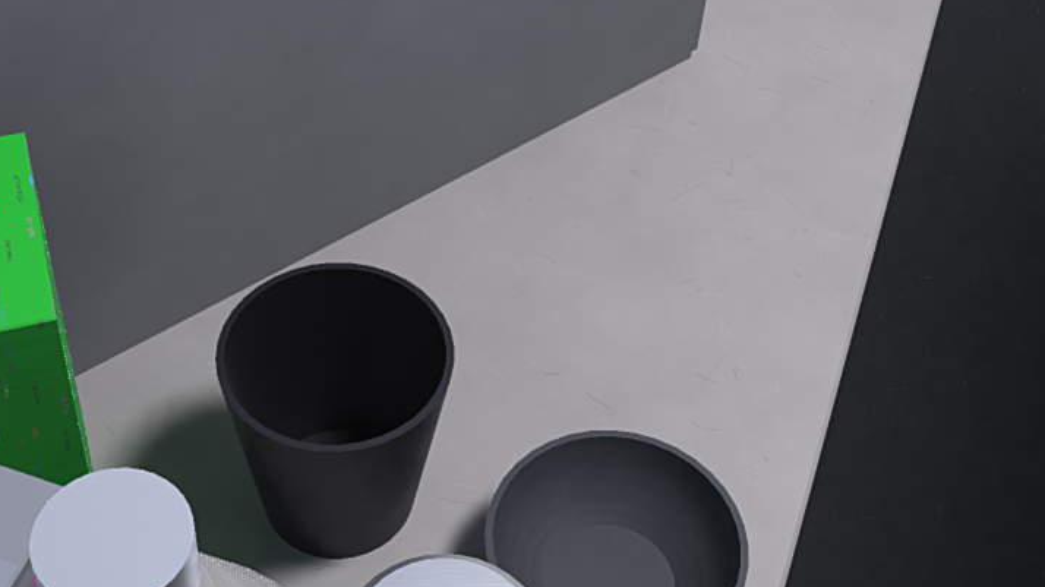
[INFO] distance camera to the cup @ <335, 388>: 67.7 centimeters
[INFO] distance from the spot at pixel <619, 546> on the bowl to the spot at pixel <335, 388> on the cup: 13.2 centimeters
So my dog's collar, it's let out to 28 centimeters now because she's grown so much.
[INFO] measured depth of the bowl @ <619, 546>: 65.7 centimeters
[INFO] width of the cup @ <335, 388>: 8.3 centimeters
